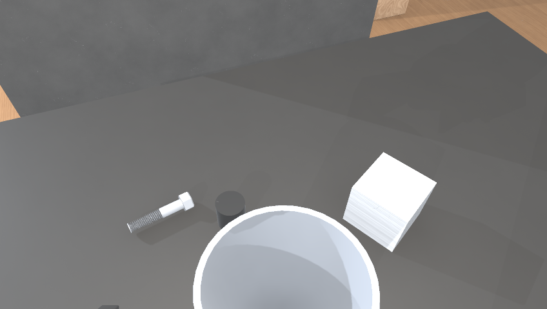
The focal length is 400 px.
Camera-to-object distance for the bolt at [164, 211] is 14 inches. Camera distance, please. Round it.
14 inches

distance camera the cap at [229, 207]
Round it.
about 13 inches

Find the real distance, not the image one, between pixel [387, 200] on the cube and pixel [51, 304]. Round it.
about 11 inches

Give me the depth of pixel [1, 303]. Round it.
about 12 inches

